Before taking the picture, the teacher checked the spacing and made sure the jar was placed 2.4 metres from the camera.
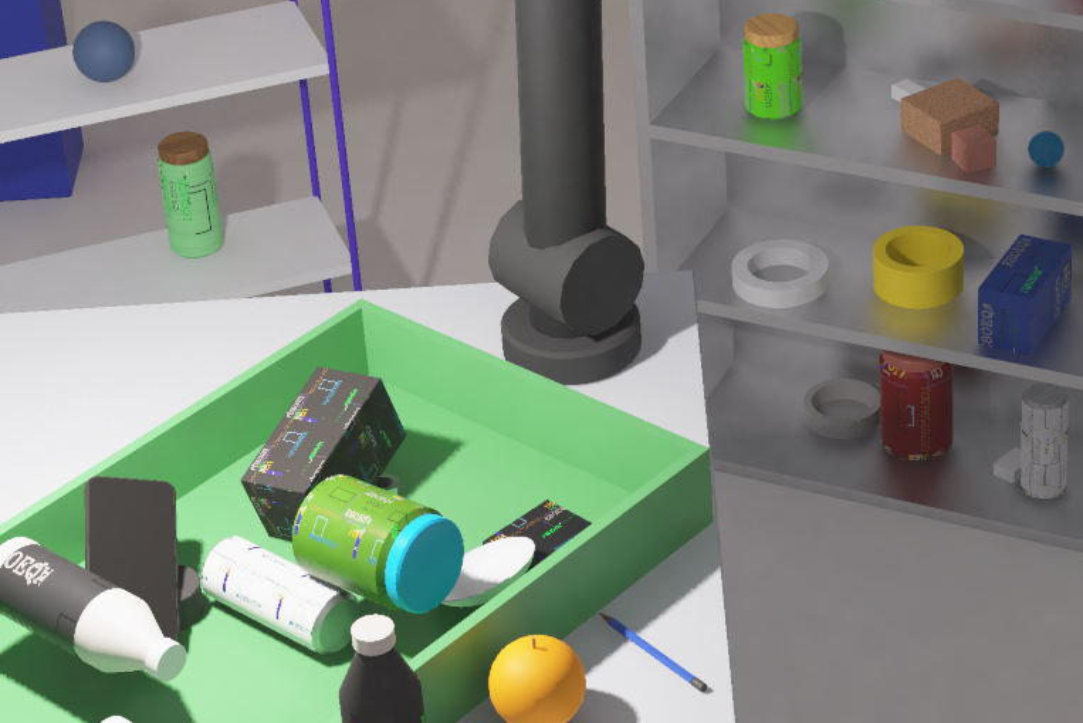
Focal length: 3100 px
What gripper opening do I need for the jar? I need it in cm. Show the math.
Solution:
Distance from the camera = 240.0 cm (as stated)
Edges: (358, 593), (398, 496)
Size in the image = √((398 - 358)² + (593 - 496)²) = 105 px
Real size = distance from the camera × size in the image / focal length = 240.0 × 105 / 3100 = 8.1 cm
